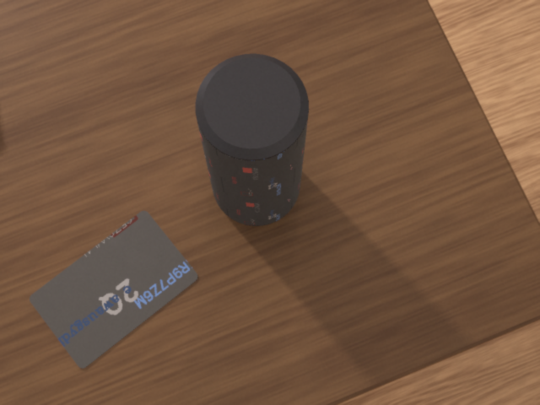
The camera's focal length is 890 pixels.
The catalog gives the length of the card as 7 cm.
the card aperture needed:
4 cm
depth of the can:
33 cm
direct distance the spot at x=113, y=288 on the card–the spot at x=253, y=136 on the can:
13 cm
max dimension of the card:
7 cm
